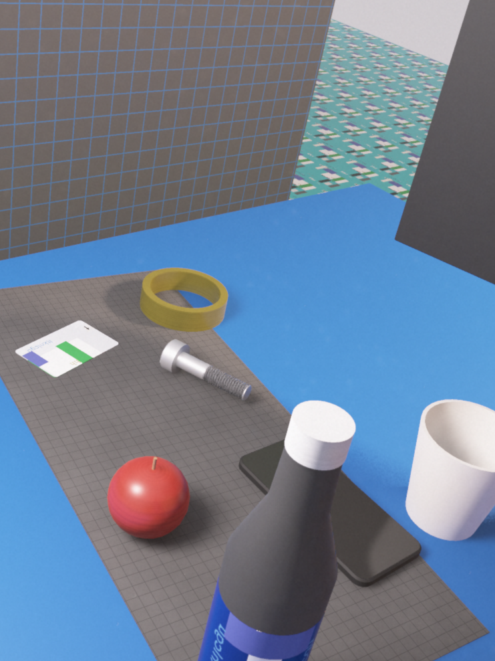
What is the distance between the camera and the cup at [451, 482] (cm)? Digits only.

63

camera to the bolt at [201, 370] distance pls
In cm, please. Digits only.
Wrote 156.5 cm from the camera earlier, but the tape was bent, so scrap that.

76.7

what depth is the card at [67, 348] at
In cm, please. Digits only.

78.8

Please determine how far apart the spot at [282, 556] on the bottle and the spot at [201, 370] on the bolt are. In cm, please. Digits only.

37.8

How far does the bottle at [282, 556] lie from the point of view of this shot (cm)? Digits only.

40.2

